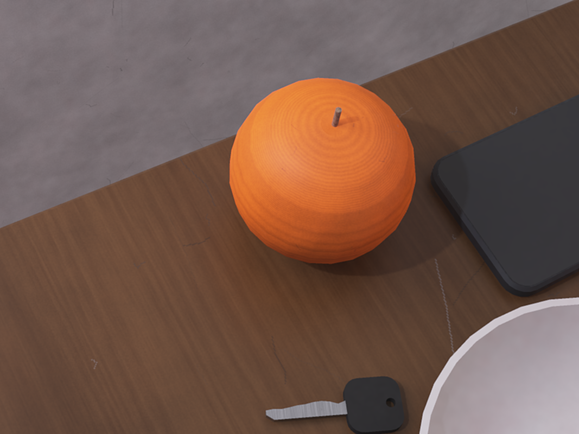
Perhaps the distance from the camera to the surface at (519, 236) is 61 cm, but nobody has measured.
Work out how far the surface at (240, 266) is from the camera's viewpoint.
50.9 cm

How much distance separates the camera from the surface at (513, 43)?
58.4 cm

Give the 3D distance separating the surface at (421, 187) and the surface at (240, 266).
9.2 cm

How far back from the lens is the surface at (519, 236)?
52.2 cm

